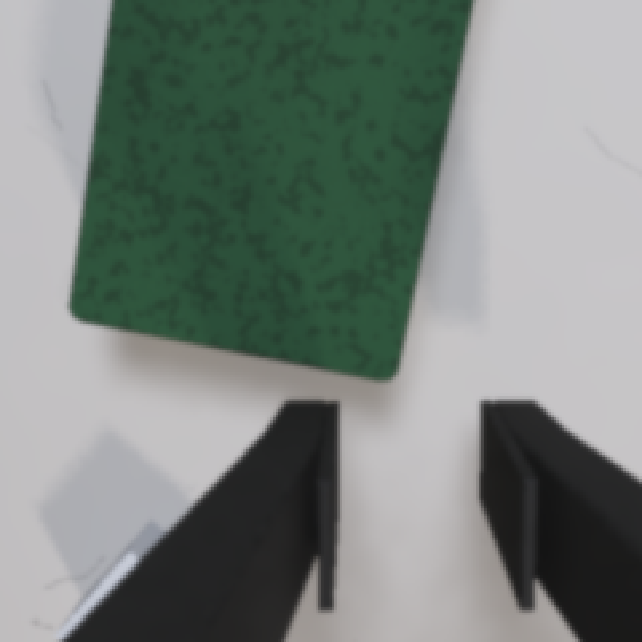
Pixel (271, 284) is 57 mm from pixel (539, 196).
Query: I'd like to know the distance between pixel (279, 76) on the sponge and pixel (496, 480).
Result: 75 mm
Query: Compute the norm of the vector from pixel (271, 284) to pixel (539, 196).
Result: 57 mm
